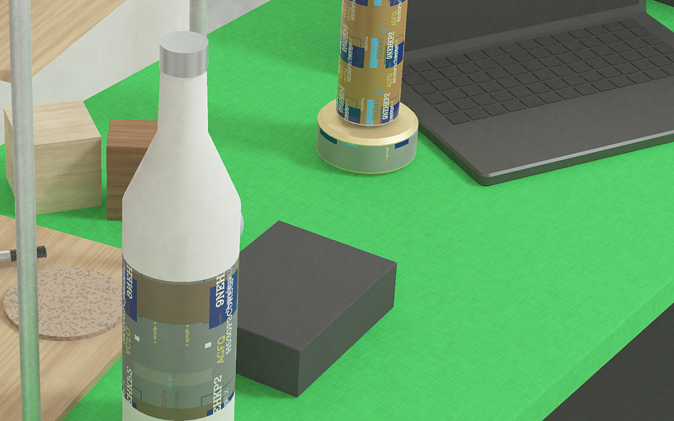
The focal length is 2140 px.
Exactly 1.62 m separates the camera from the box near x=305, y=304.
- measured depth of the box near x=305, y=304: 1.62 m.
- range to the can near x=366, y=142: 1.86 m.
